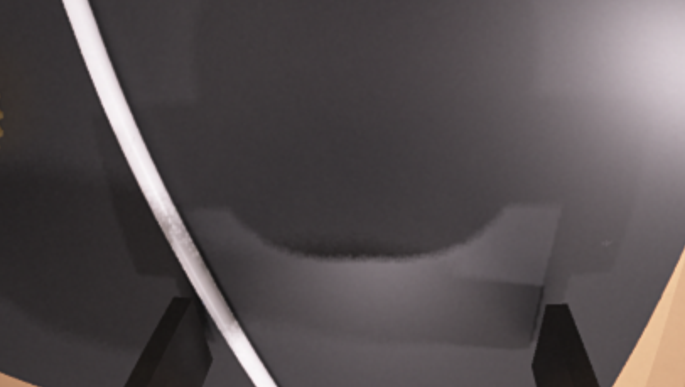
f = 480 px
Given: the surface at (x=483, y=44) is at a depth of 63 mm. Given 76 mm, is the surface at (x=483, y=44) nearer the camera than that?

yes

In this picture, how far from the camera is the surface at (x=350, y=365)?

roughly 95 mm

